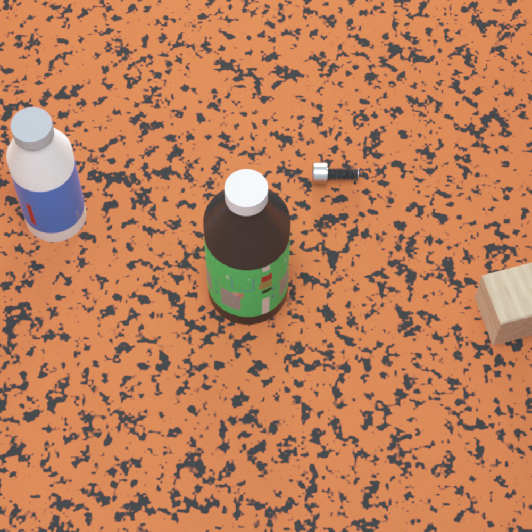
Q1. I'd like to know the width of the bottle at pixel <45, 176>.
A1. around 0.048 m

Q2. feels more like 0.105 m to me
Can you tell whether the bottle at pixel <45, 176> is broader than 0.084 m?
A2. nope

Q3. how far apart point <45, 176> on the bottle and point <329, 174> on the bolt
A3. around 0.239 m

